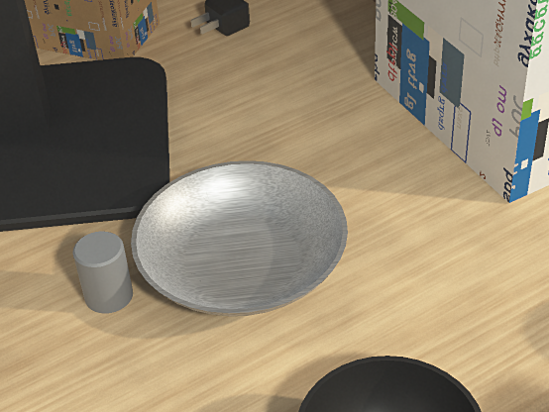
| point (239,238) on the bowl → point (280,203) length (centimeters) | 3.6 |
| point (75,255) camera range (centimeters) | 60.7 |
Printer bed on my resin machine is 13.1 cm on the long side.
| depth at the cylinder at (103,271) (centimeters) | 60.4 |
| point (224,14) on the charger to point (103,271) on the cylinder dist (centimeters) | 28.8 |
